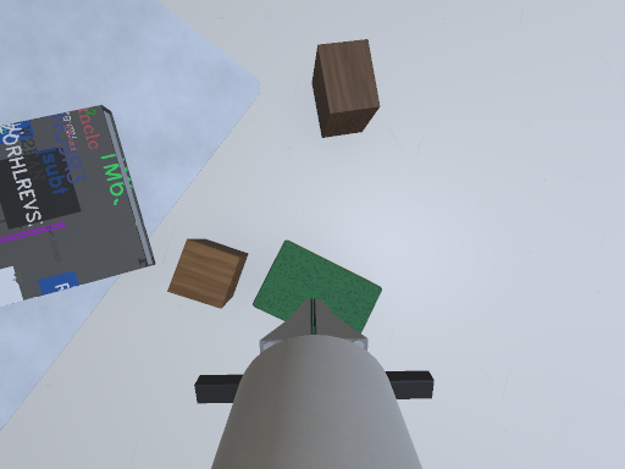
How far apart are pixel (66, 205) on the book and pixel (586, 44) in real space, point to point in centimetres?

approx. 53.6 centimeters

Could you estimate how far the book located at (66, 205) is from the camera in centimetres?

approx. 20.4 centimeters

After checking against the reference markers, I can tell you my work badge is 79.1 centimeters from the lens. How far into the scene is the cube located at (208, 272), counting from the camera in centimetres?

approx. 18.7 centimeters

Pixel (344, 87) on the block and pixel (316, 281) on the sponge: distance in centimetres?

approx. 15.6 centimeters

